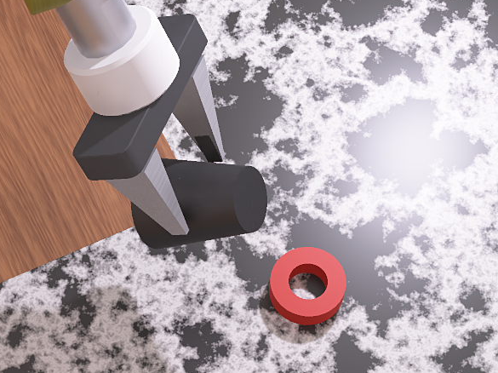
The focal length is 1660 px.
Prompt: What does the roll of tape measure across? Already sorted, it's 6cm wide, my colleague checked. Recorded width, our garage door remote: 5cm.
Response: 6cm.

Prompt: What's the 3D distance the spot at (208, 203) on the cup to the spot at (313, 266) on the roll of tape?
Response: 15cm.

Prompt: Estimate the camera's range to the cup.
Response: 122cm.

